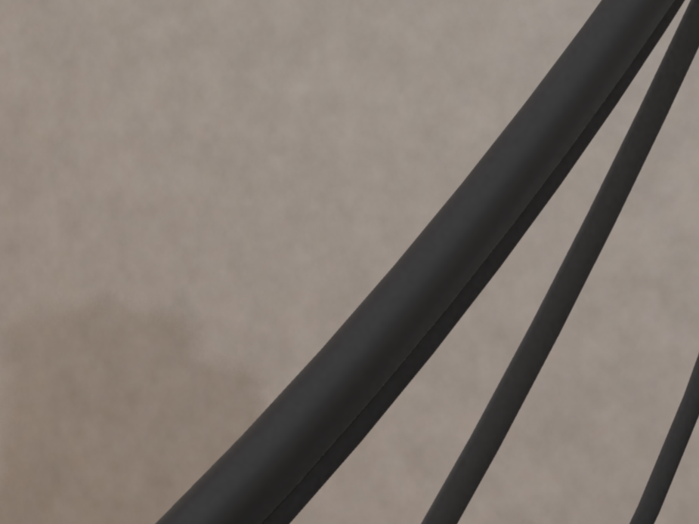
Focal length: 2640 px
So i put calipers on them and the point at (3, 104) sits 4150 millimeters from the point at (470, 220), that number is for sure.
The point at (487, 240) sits 527 millimeters from the camera.
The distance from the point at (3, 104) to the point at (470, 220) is 4150 millimeters.
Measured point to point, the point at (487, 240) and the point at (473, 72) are 3565 millimeters apart.
